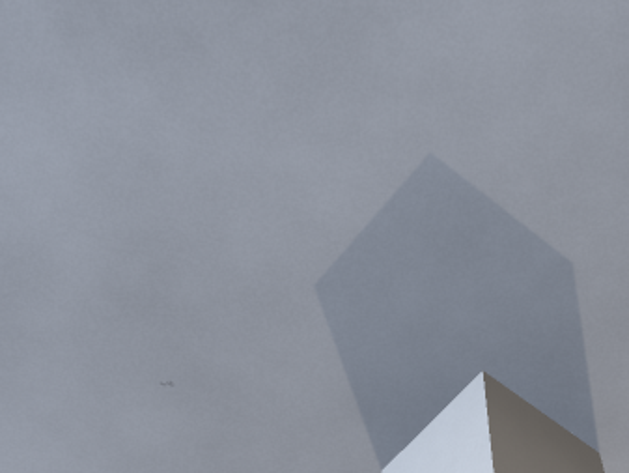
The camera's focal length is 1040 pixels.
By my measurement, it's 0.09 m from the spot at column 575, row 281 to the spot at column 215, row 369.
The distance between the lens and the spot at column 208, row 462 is 0.27 m.
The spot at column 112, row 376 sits 0.26 m from the camera.
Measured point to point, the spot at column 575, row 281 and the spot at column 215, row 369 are 0.09 m apart.
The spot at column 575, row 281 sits 0.24 m from the camera.
